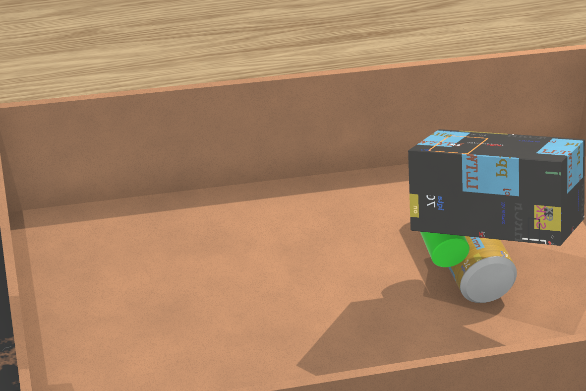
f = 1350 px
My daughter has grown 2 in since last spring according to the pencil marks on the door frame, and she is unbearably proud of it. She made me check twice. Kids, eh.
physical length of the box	5.8 in
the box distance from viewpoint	43 in
